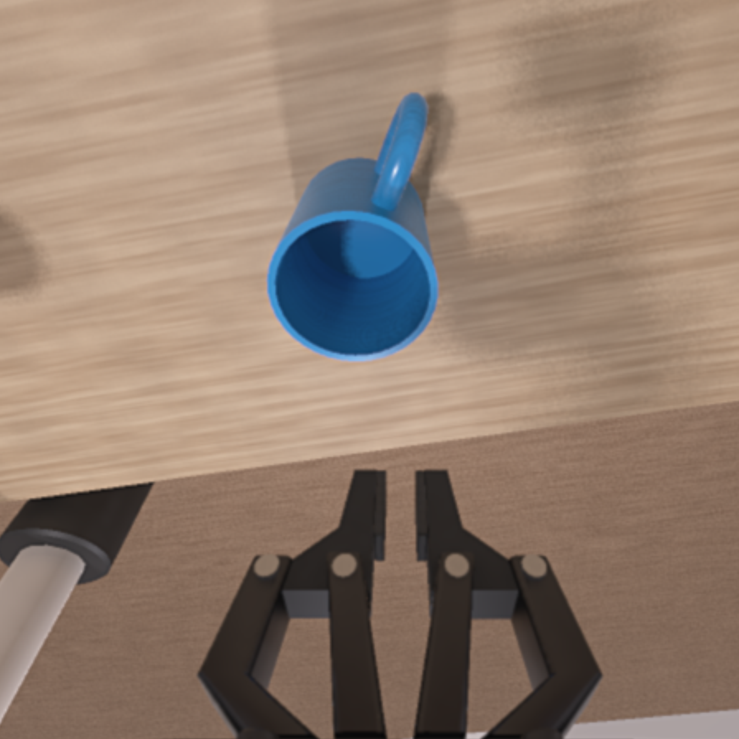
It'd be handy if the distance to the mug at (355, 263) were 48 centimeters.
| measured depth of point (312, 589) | 8.8 centimeters |
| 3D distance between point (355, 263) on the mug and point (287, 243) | 8.5 centimeters |
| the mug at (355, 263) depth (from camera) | 23.8 centimeters |
